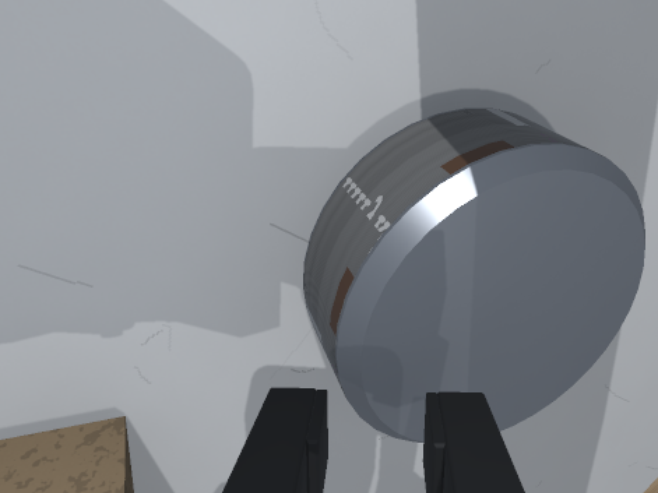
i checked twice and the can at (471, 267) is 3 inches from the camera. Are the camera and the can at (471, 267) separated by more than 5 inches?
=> No
